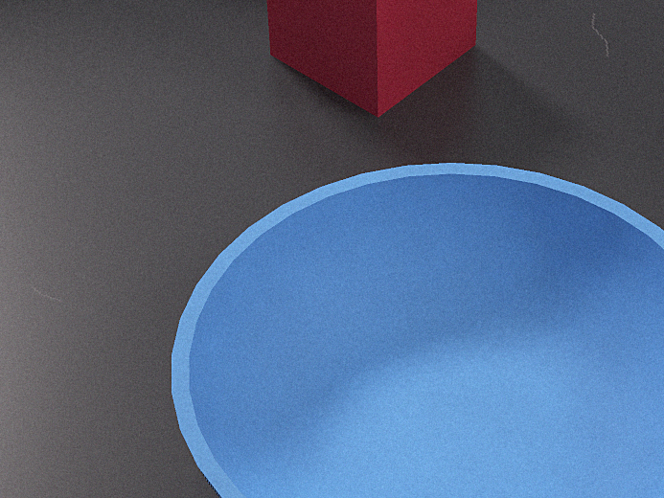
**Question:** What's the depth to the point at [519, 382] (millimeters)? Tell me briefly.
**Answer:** 340 mm, roughly.

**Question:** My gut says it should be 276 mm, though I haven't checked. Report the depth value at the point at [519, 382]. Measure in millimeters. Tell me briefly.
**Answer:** Somewhere near 340 mm.

